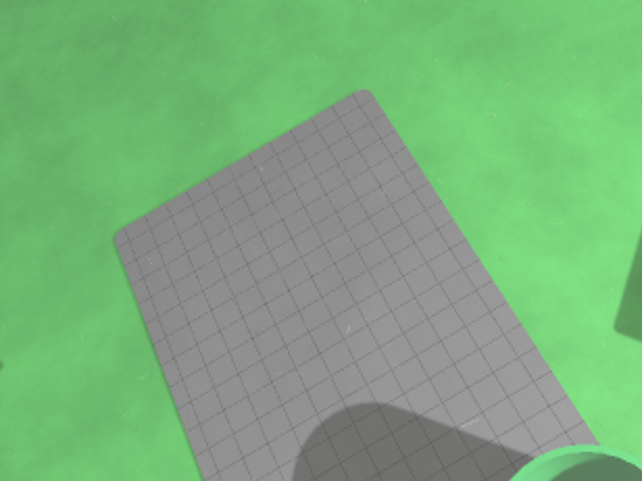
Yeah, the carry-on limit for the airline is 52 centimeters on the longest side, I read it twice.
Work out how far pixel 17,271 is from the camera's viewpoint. 56 centimeters
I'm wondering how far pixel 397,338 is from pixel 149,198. 22.1 centimeters
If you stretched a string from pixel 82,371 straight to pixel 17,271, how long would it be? 10.4 centimeters
